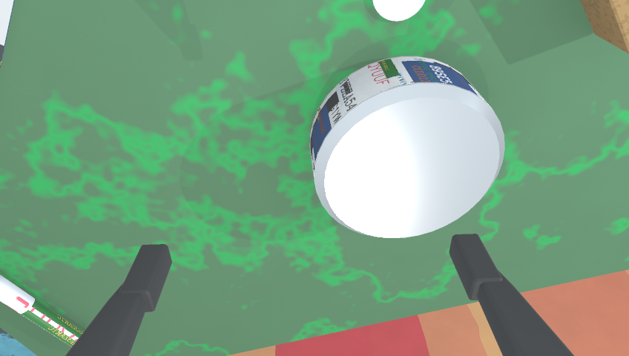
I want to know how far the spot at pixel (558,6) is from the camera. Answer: 7 inches
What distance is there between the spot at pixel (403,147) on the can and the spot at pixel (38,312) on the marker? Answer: 10 inches
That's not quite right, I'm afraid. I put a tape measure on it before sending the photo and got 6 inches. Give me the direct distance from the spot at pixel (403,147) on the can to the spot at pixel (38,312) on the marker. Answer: 6 inches
